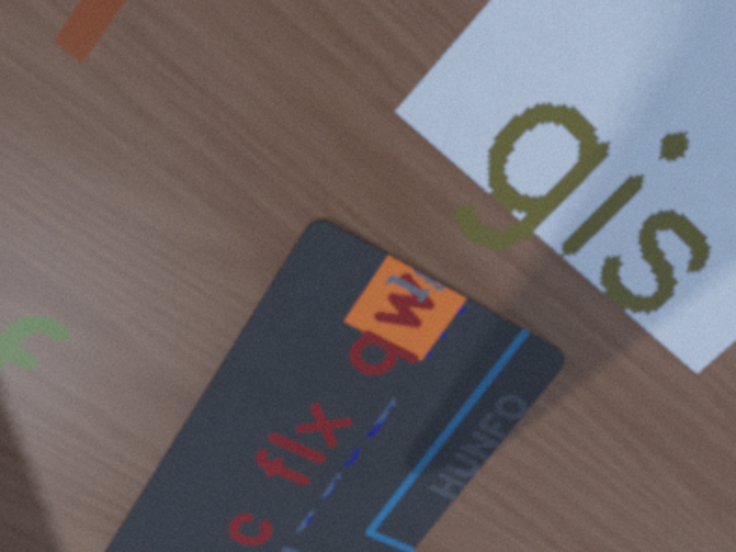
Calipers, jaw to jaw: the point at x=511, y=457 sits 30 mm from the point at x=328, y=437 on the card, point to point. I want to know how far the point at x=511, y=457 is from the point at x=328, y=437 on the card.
30 mm

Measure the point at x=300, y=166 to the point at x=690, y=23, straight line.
52 mm

